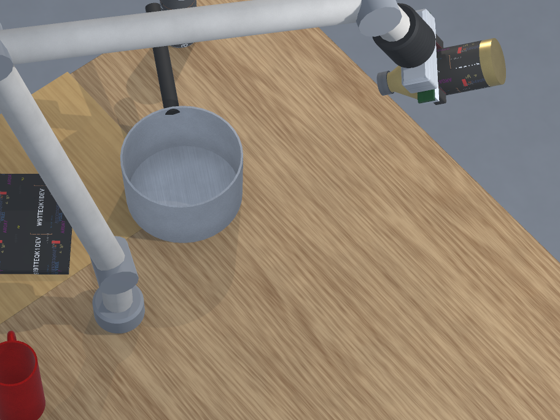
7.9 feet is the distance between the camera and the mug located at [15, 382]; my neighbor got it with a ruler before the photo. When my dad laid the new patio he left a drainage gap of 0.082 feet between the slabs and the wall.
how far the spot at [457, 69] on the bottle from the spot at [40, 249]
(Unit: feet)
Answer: 1.8 feet
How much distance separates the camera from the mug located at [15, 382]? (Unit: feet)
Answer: 7.9 feet
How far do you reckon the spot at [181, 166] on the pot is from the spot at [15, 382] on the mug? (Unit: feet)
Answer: 1.1 feet
